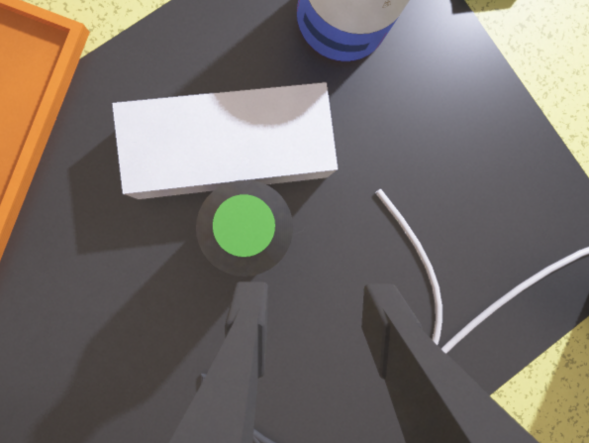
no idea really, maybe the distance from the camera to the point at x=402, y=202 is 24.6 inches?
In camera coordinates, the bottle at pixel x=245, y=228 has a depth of 8.4 inches.
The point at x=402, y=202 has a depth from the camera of 13.9 inches.
